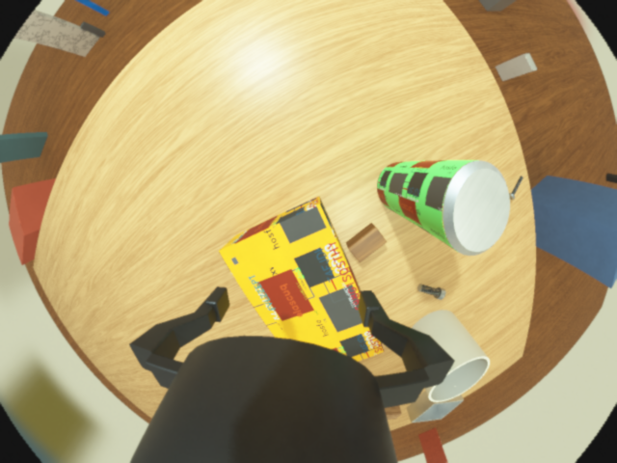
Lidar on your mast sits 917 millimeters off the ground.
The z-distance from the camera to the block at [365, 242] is 215 millimeters.
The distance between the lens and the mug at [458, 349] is 186 millimeters.
